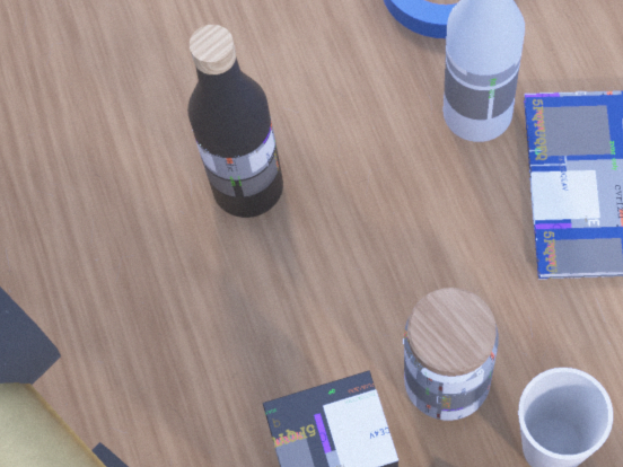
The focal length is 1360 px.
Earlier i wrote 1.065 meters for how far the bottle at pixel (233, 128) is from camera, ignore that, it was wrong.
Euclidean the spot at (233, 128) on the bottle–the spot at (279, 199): 0.153 meters
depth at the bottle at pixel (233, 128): 0.998 meters
